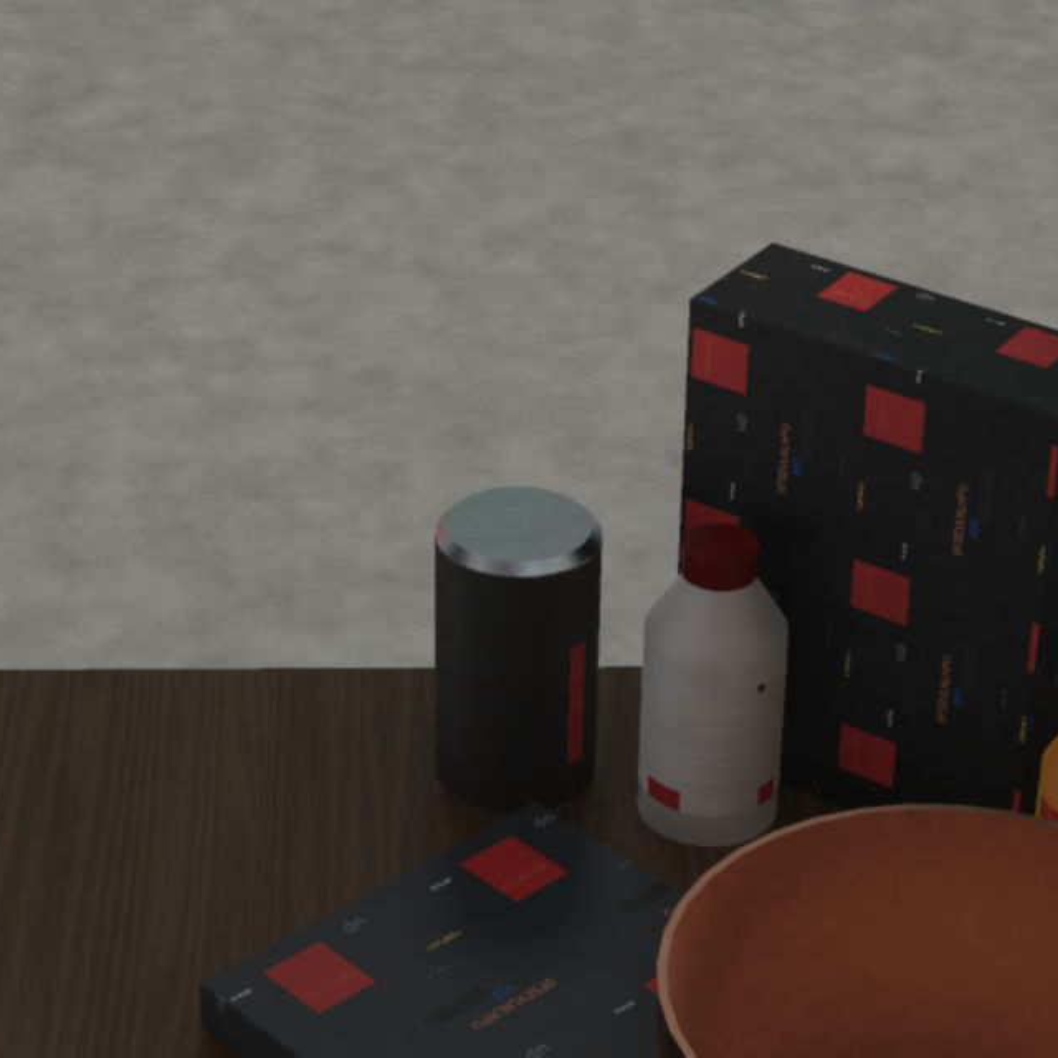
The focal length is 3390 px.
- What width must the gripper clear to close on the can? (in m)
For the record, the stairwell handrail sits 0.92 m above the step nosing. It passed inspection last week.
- 0.06 m
